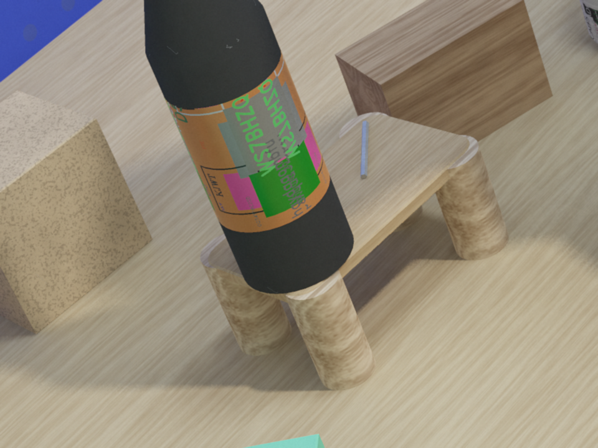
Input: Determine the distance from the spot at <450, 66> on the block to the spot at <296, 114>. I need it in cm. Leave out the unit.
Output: 19.7
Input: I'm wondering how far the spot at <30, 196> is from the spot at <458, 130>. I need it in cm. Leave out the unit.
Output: 24.8
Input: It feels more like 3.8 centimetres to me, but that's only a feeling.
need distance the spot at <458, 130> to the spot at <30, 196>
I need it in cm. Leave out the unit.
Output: 24.8
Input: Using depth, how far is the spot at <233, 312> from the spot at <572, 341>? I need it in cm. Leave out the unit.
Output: 18
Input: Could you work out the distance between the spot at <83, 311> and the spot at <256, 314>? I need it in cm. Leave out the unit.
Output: 14.5
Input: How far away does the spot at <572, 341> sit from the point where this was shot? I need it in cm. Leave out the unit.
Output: 95.8
